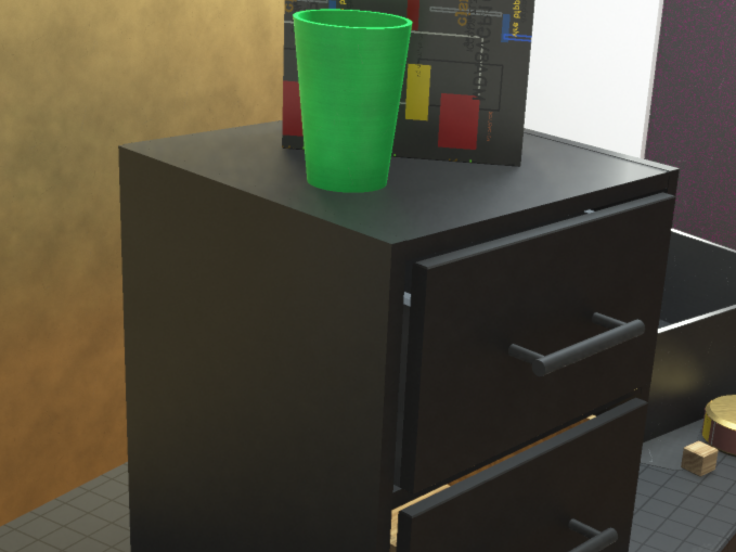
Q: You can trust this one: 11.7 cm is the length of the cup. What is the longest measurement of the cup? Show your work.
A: Actual span = 11.7 cm (from the question)
No estimate is needed, so the answer is 11.7 cm.
